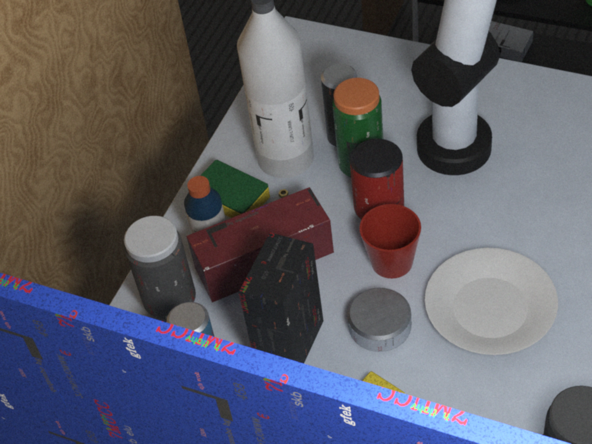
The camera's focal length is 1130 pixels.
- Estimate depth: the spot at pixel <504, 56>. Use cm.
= 299.1
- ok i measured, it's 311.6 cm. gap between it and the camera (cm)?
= 311.6
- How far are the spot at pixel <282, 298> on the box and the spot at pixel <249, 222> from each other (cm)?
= 24.2
